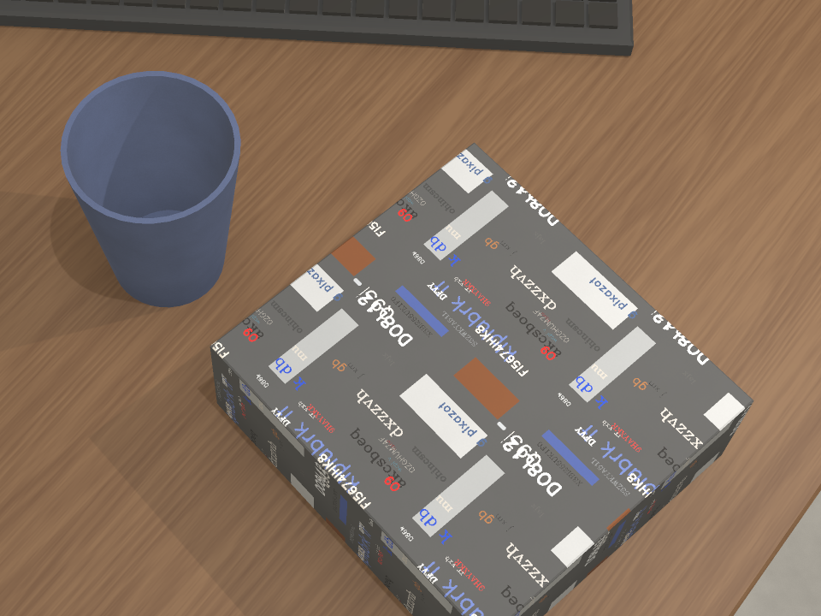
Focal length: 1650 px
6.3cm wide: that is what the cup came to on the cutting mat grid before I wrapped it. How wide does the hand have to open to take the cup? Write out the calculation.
Actual size = 6.3 cm, as given
No estimate is needed, so the answer is 6.3 cm.
